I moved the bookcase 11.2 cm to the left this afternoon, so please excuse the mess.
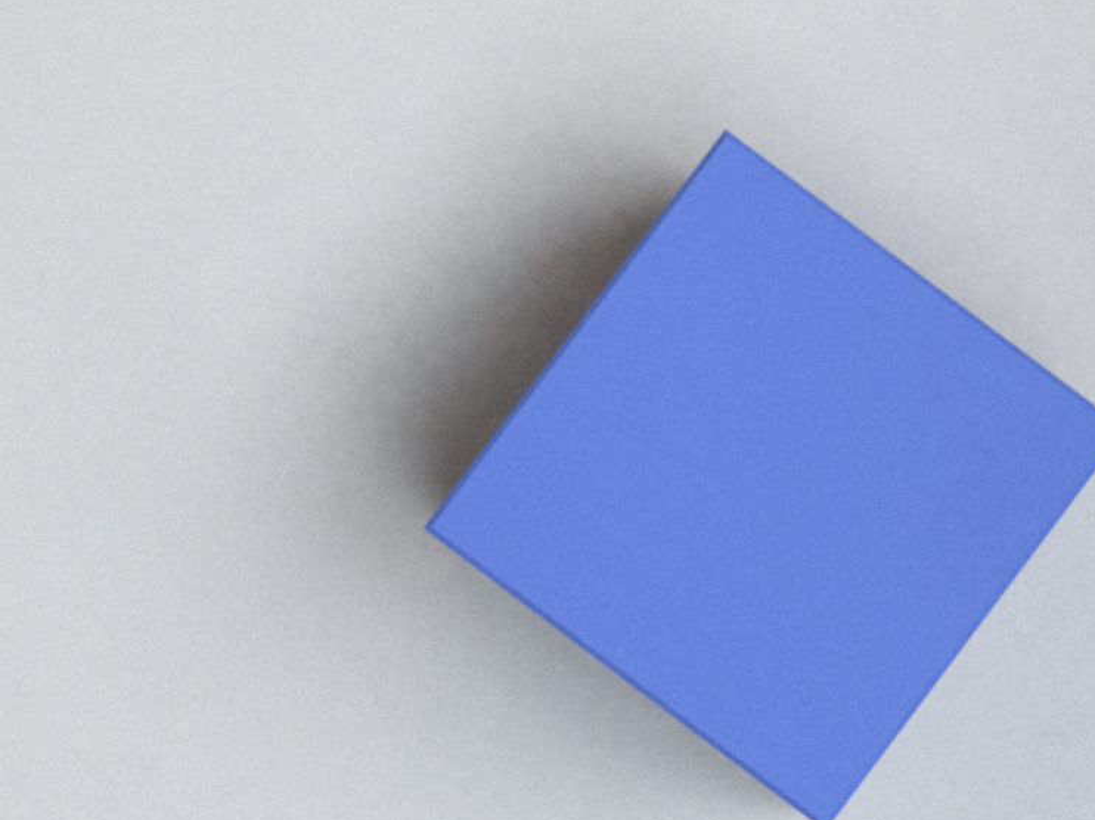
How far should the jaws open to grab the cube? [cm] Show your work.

Distance from the camera ~ 44.1 cm
Edge pixels: (574, 329), (974, 629)
Apparent span = sqrt((974 - 574)**2 + (629 - 329)**2) = 500 px
Focal length ~ 3900 px
Physical span = distance from the camera * apparent span / focal length = 44.1 * 500 / 3900 = 5.7 cm
